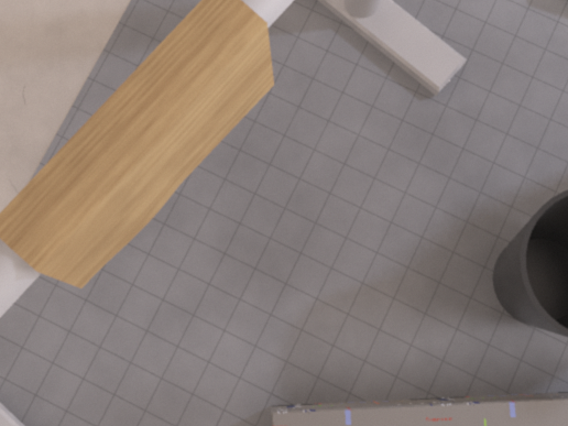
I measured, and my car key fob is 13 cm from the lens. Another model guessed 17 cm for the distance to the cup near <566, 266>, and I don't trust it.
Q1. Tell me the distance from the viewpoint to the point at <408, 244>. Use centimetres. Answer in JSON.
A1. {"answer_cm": 50.5}

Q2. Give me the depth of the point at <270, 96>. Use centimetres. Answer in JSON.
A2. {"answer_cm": 52.1}

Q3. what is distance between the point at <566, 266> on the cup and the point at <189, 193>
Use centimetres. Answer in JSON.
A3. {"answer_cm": 25}

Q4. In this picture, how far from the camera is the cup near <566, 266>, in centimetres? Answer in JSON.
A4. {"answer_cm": 50}

